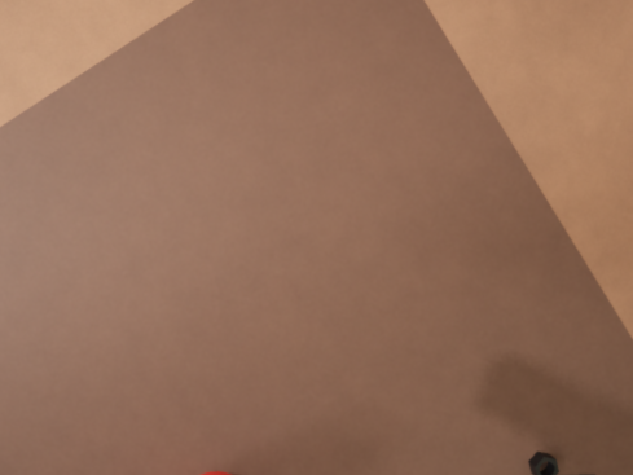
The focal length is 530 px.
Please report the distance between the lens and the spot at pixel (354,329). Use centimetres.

28.1cm.

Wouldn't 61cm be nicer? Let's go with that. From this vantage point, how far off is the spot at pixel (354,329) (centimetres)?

28.1cm.

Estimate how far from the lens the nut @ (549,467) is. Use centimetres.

30.3cm.

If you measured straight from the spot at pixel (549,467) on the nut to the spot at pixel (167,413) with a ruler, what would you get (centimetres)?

21.1cm.

